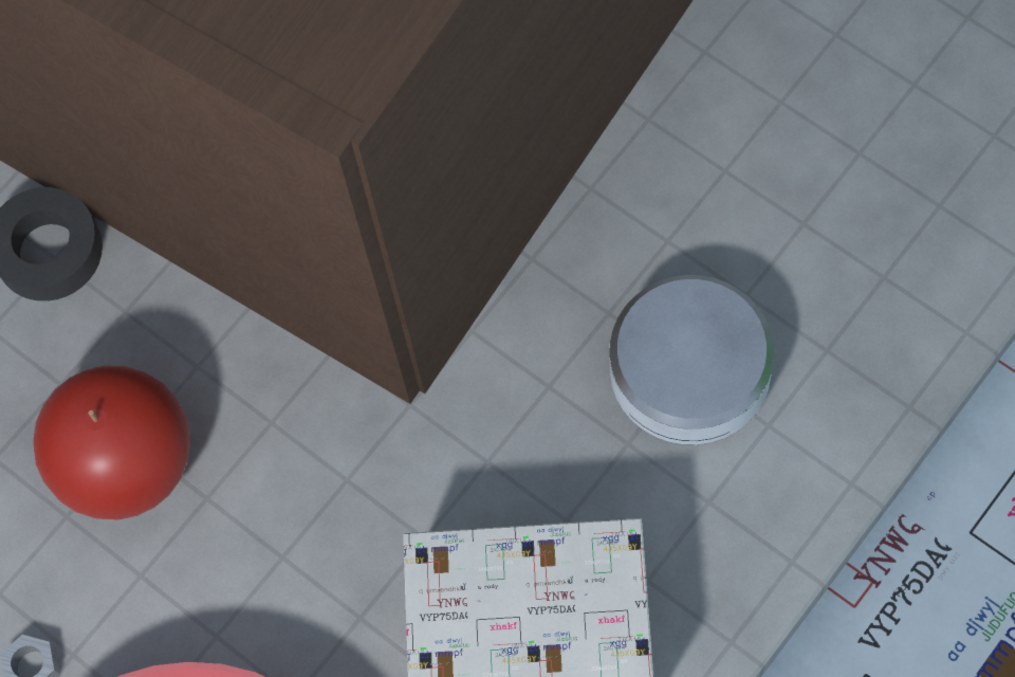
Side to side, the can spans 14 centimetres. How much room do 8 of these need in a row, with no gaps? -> It works out to 112 centimetres.
